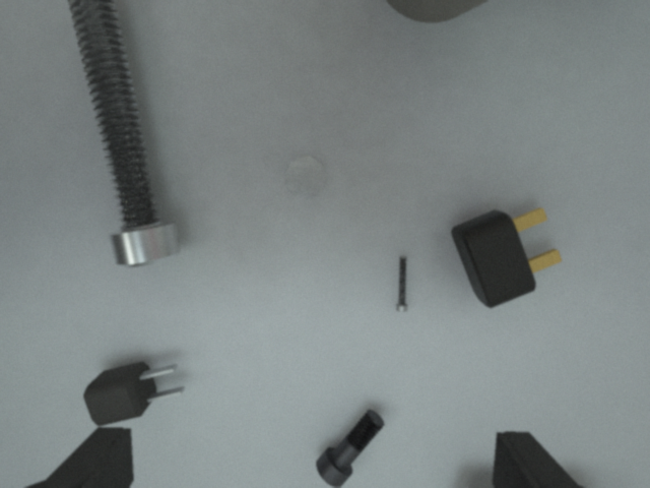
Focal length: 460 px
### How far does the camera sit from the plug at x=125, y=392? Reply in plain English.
The z-distance from the camera to the plug at x=125, y=392 is 22 centimetres.

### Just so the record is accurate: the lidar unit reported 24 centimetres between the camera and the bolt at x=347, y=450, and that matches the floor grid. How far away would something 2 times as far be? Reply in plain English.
That would be 48 centimetres.

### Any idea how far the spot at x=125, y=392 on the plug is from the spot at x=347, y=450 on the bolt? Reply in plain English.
Straight-line distance, the spot at x=125, y=392 on the plug to the spot at x=347, y=450 on the bolt: 11 centimetres.

